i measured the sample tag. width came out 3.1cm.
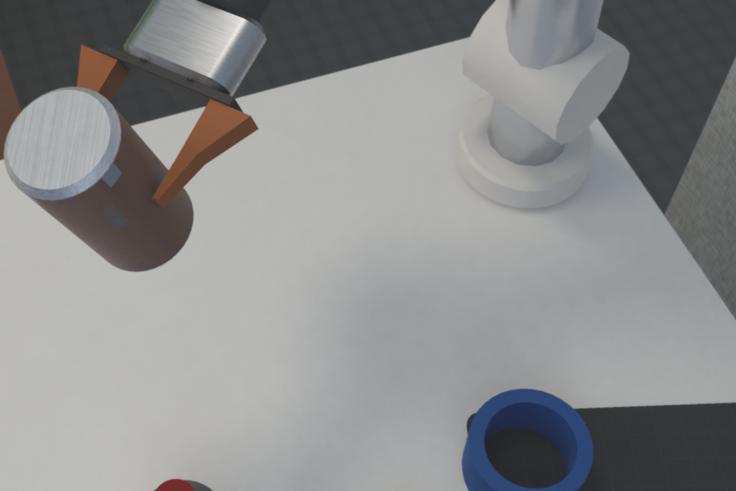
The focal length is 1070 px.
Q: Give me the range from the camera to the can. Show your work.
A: True span ≈ 6.4 cm
Opposite edges: (64, 225), (138, 135)
Span in pixels = √((138 − 64)² + (225 − 135)²) = 117 px
Depth = focal length × true span / span in pixels = 1070 × 6.4 / 117 = 58.5 cm
